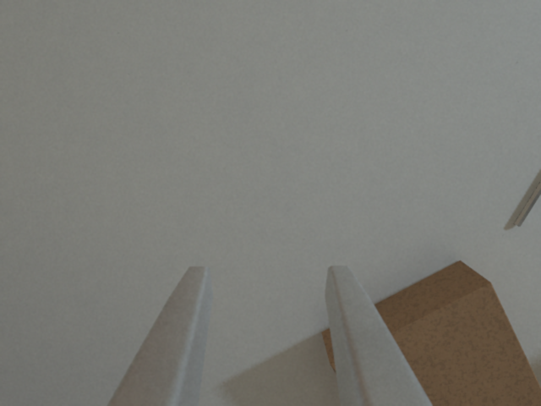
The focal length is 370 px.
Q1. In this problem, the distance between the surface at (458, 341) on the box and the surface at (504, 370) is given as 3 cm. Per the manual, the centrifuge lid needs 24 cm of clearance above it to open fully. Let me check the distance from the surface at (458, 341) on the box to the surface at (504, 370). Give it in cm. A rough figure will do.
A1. 3 cm

